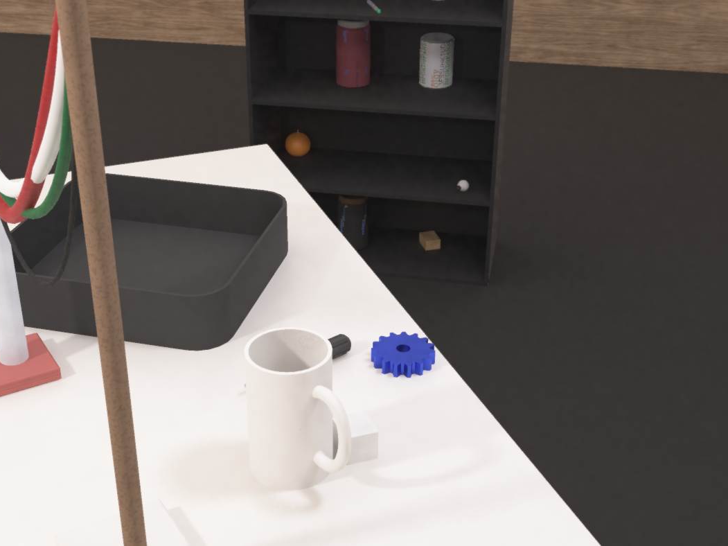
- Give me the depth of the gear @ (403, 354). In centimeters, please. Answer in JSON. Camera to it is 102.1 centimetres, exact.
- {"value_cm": 102.1}
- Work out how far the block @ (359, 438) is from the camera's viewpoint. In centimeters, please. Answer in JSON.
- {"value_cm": 89}
